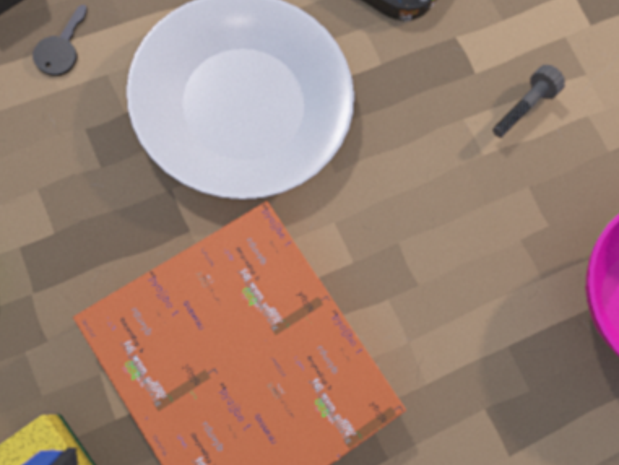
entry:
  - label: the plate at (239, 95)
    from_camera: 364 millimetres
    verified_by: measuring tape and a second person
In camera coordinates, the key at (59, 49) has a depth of 366 millimetres.
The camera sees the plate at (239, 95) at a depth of 364 millimetres.
